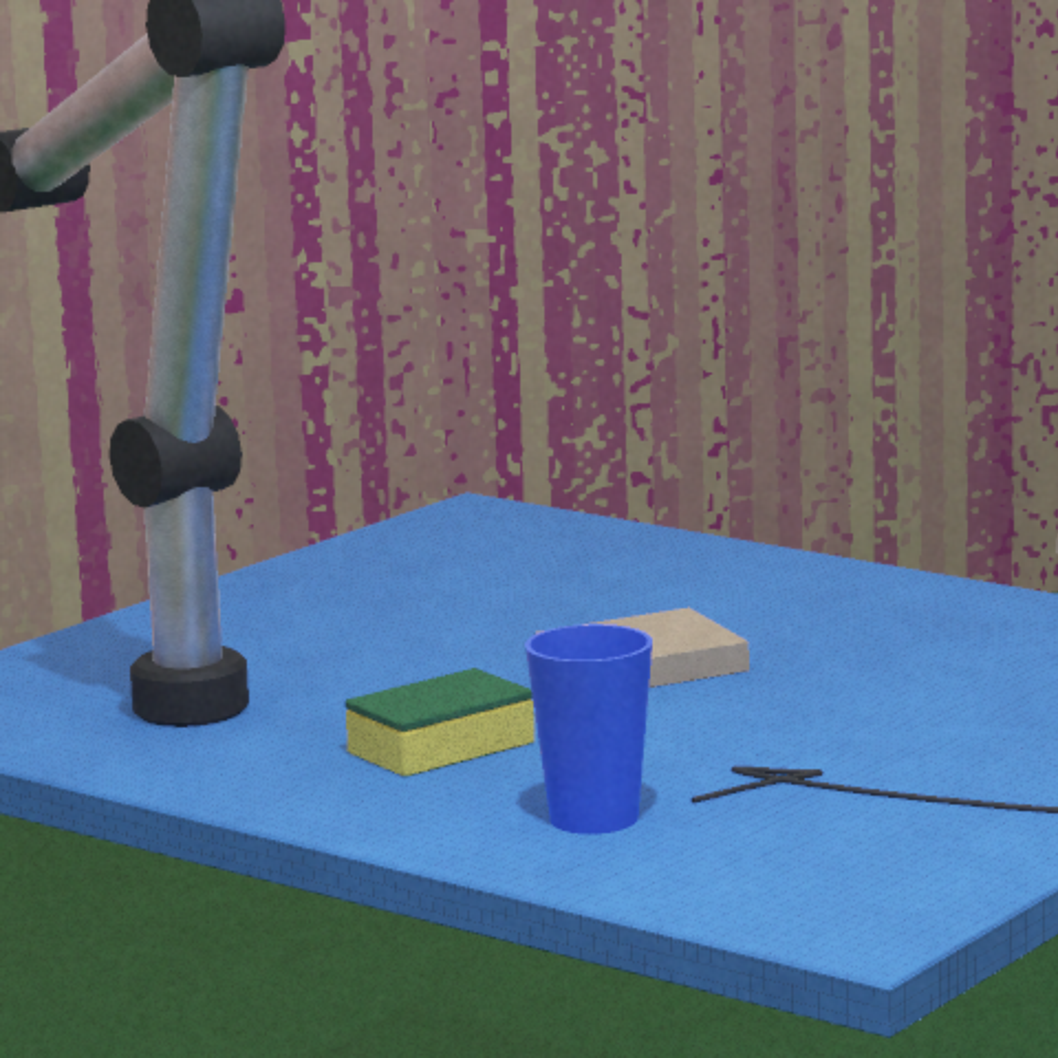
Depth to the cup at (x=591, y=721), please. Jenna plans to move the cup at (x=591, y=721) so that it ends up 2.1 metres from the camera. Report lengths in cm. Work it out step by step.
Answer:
Physical size ≈ 12.4 cm
Endpoints: (588, 624), (588, 832)
Apparent size = 832 - 624 = 208 px
Focal length ≈ 3680 px
Depth = focal length * physical size / apparent size = 3680 * 12.4 / 208 = 219.4 cm
